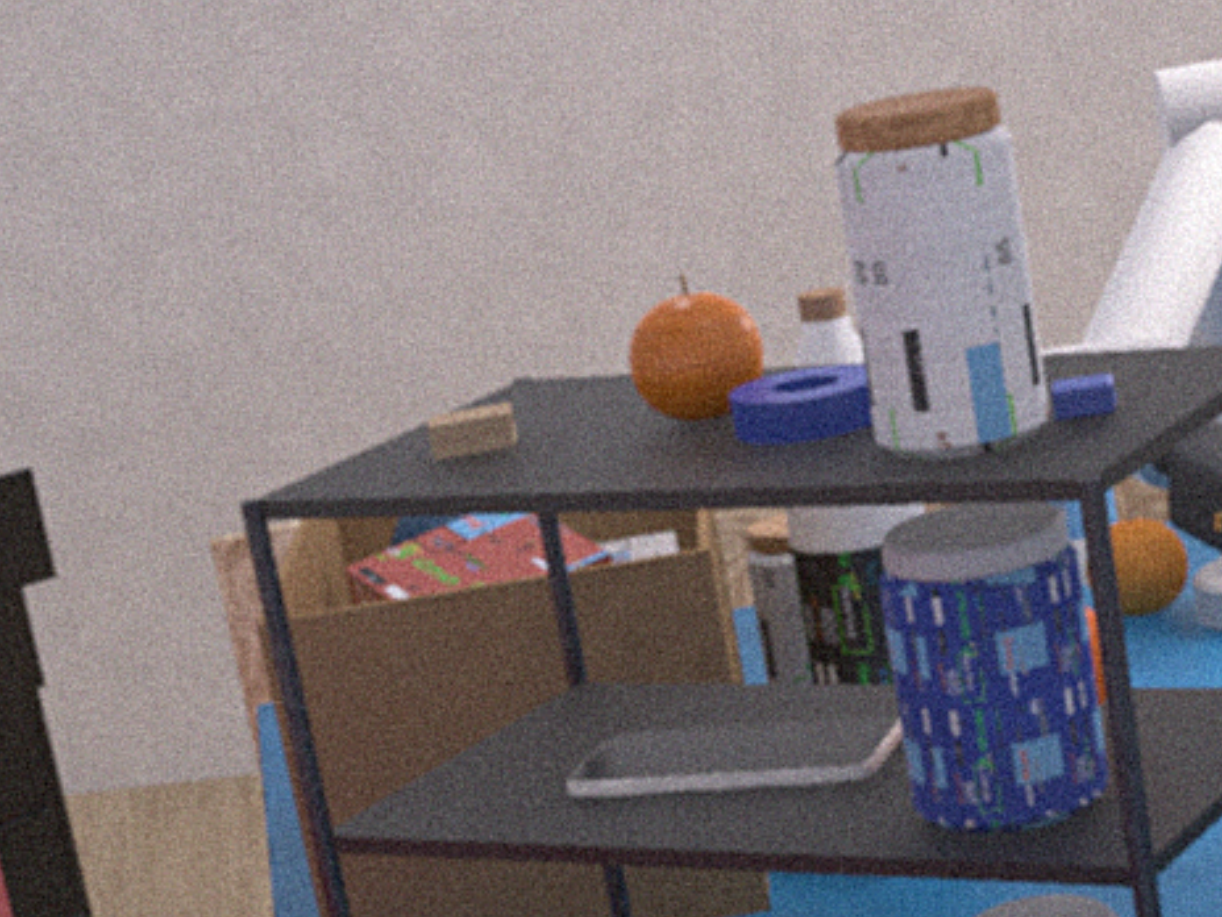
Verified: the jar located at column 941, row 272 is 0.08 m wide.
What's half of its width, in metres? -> 0.04 m
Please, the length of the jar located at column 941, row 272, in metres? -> 0.17 m
